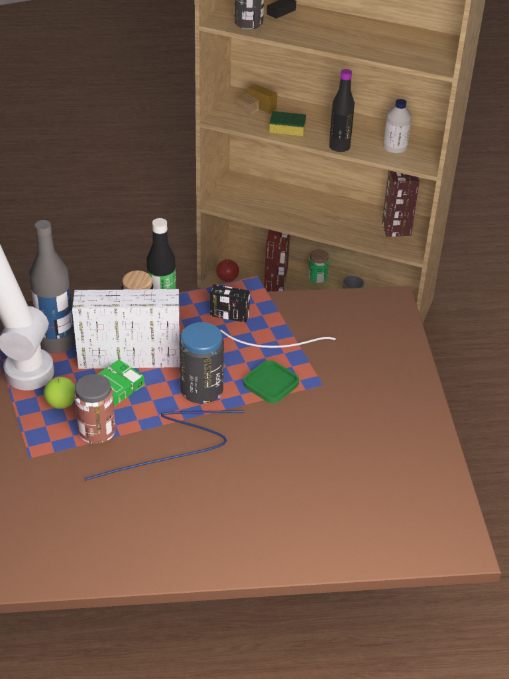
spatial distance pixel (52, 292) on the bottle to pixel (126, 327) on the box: 0.5 feet
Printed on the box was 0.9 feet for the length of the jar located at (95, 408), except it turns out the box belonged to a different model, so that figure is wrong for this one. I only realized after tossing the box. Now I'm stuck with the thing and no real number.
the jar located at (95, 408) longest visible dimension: 0.4 feet
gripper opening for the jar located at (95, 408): 0.2 feet
